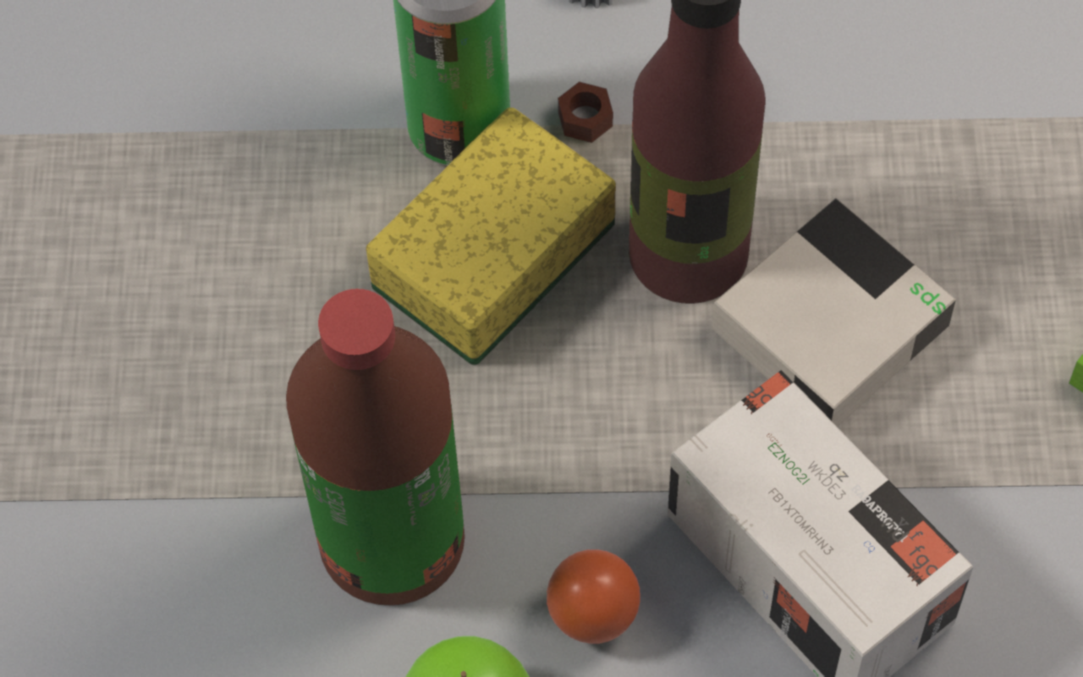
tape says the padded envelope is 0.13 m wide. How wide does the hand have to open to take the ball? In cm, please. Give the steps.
Depth: about 116.9 cm
Edges: (560, 563), (626, 629)
Apparent size = sqrt((626 - 560)^2 + (629 - 563)^2) = 93 px
Focal length: about 2580 px
Real size = depth * apparent size / focal length = 116.9 * 93 / 2580 = 4.2 cm
